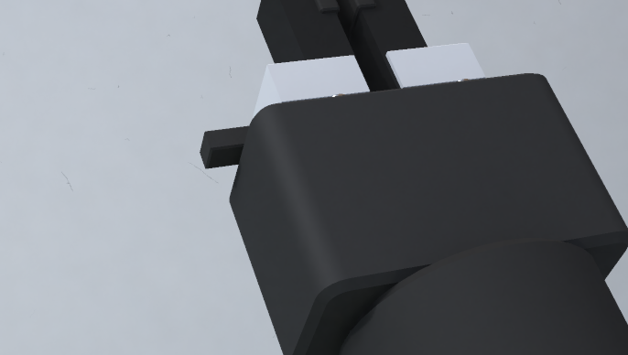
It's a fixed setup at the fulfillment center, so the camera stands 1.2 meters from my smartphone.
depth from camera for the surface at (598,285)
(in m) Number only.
0.282
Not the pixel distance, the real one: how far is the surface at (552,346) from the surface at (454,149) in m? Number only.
0.06
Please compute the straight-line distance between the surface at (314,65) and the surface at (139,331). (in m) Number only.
1.052
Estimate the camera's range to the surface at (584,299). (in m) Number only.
0.274
